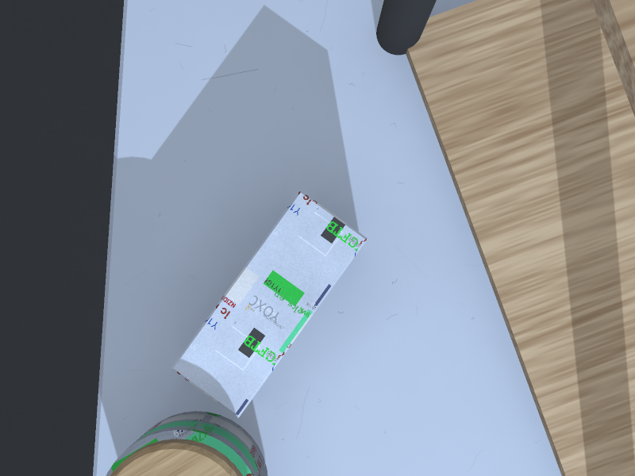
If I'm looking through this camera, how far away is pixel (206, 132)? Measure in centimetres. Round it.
It's roughly 54 centimetres from the lens.
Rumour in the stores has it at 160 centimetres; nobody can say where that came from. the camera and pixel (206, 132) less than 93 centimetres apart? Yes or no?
Yes.
